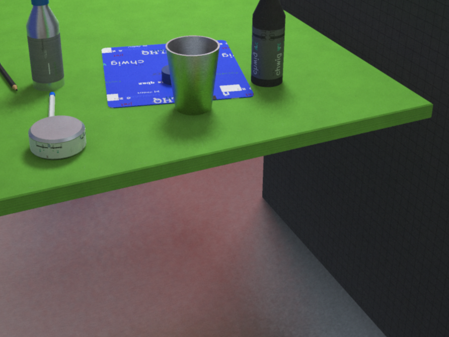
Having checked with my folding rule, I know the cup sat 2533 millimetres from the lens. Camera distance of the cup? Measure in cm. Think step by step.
Distance ≈ 253.3 cm (given)
No estimate is needed, so the answer is 253.3 cm.
